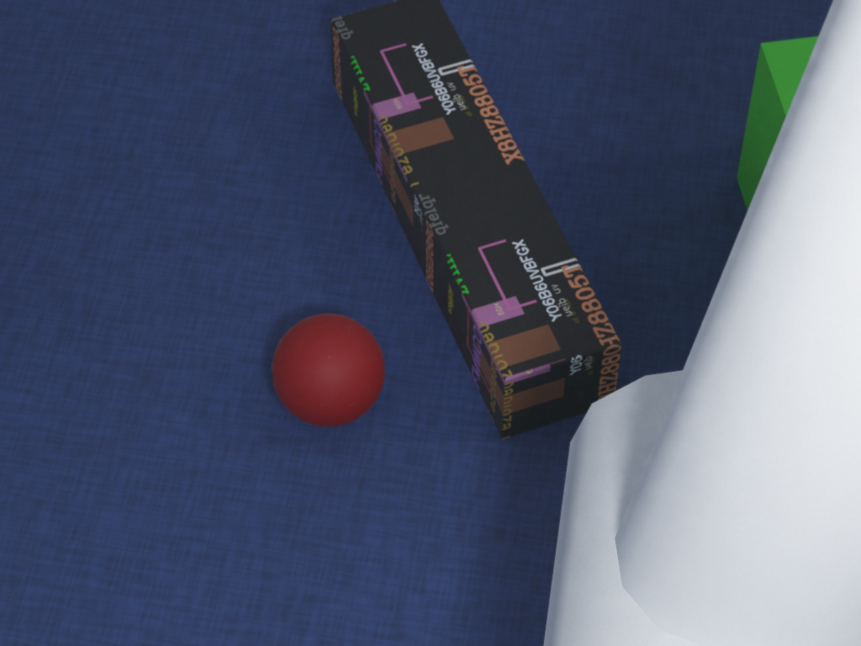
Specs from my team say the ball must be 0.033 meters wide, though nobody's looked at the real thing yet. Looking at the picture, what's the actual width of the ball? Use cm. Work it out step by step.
Distance ≈ 75.1 cm
Edge pixels: (272, 370), (384, 370)
Apparent size = 384 - 272 = 112 px
Focal length ≈ 2160 px
True size = distance * apparent size / focal length = 75.1 * 112 / 2160 = 3.9 cm
